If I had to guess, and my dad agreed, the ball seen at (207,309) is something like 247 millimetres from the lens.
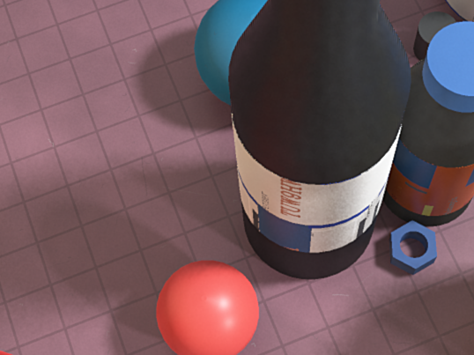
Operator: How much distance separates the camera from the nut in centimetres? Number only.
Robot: 43.6
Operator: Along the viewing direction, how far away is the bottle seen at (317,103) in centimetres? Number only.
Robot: 29.3
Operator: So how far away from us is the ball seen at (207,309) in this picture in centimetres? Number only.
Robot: 39
